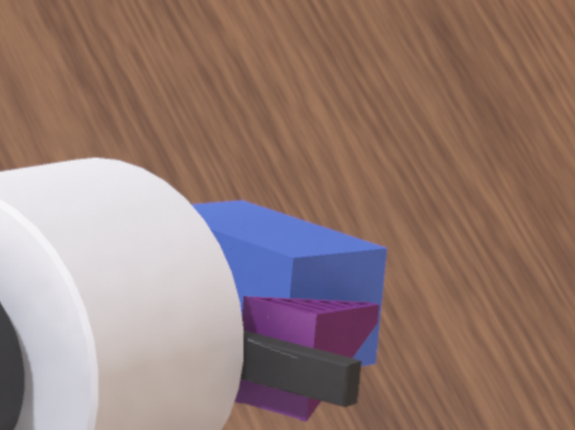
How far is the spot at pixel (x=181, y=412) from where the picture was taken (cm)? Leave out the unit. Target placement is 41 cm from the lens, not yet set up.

51.4

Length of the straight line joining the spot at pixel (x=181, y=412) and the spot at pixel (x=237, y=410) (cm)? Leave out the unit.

94.8

